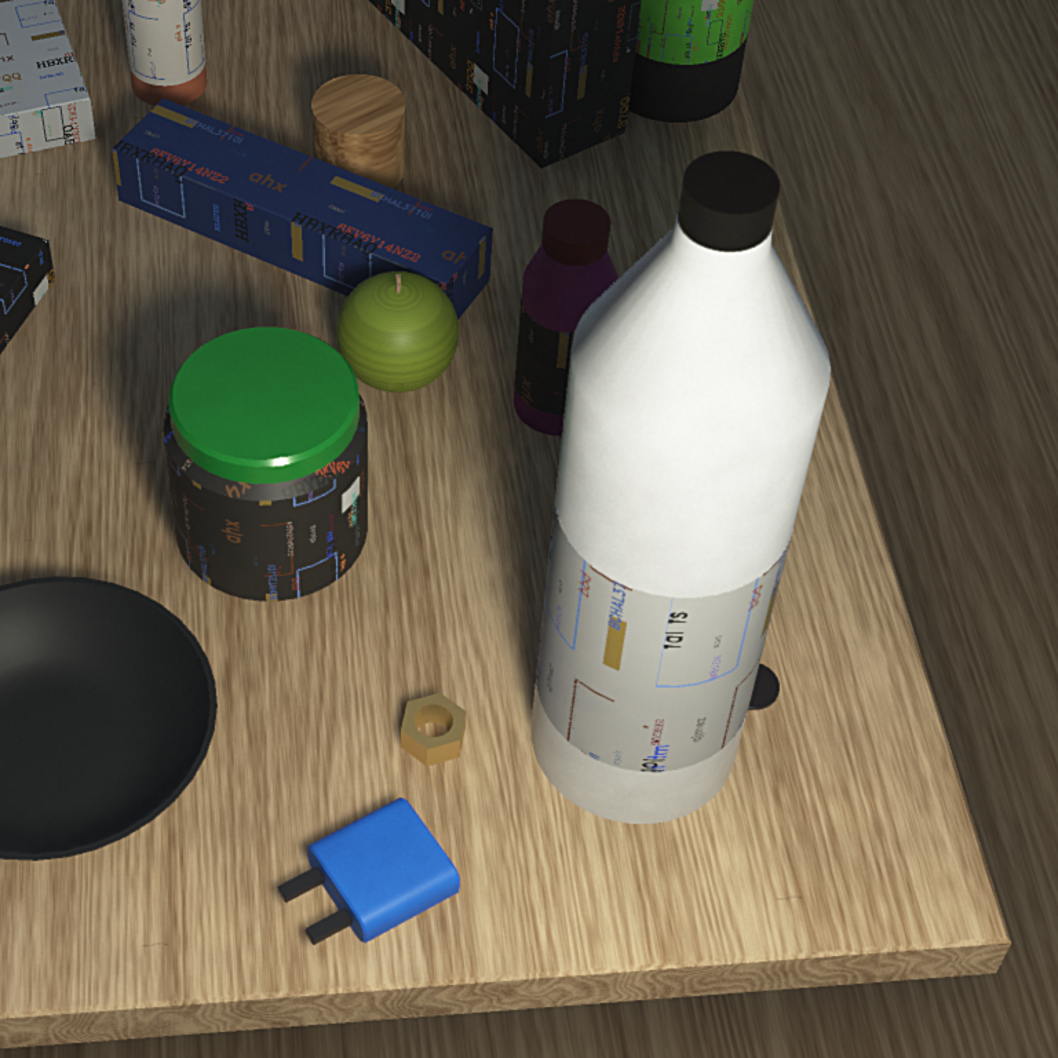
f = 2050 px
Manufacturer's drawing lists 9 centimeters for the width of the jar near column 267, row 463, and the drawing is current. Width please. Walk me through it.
Real size = 9.0 cm (from the question)
There's nothing to calculate: the width is 9.0 cm.
